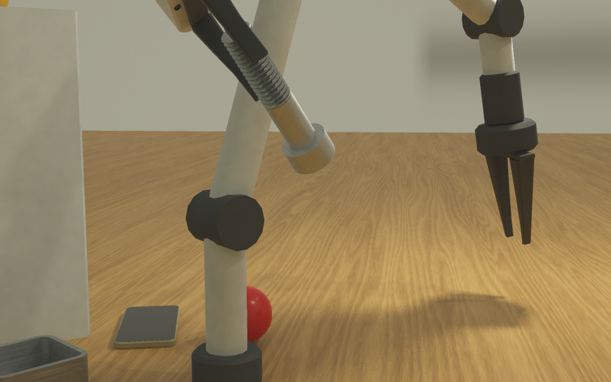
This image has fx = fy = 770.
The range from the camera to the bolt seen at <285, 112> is 47 cm.
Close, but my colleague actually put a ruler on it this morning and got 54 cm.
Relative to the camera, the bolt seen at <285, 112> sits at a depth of 54 cm.
